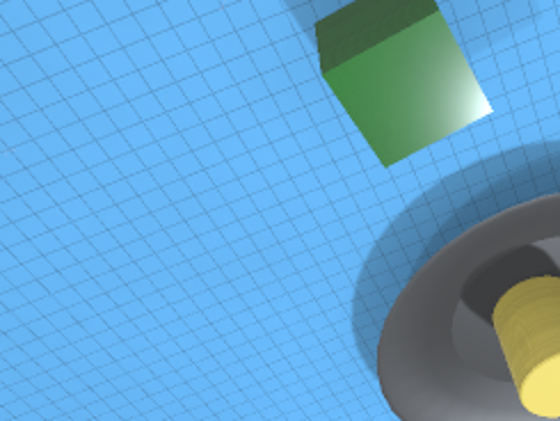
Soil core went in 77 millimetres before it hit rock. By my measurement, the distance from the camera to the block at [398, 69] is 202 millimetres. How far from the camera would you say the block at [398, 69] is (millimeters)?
202 millimetres
